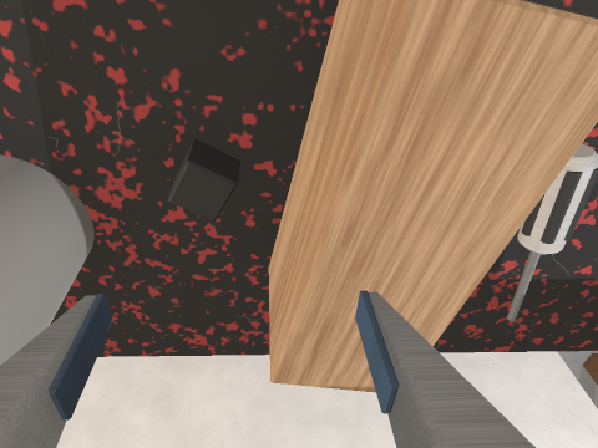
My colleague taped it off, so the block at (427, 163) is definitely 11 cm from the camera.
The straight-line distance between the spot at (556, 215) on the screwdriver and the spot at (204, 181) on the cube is 17 cm.
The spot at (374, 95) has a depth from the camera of 10 cm.
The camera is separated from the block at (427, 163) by 11 cm.
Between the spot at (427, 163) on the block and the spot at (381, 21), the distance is 4 cm.
